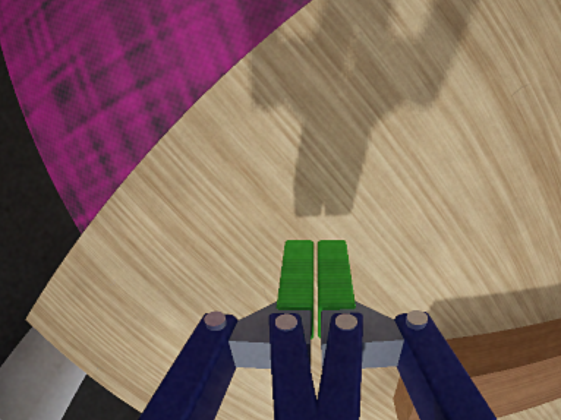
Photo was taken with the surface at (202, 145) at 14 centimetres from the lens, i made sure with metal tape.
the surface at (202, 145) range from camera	14 centimetres
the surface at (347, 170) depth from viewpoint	14 centimetres
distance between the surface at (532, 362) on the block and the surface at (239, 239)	18.1 centimetres
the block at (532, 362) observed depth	14.5 centimetres
